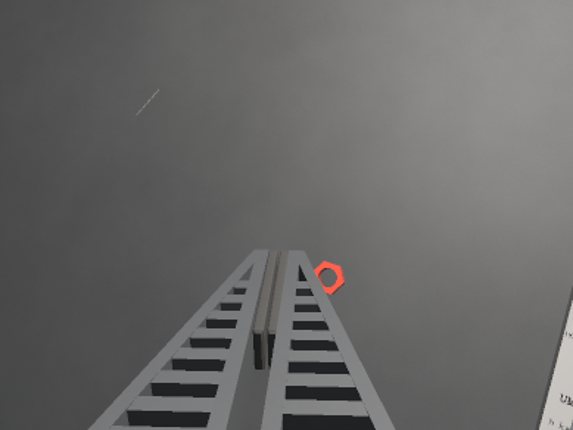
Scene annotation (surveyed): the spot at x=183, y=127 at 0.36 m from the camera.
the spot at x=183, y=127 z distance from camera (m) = 0.36
